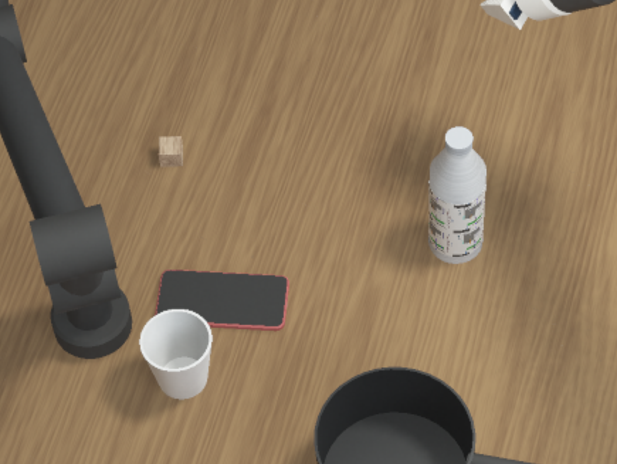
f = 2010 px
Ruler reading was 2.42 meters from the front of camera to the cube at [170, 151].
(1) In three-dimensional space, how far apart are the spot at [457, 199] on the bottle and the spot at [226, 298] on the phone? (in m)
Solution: 0.3 meters.
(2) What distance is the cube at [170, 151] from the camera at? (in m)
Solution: 2.42 meters.
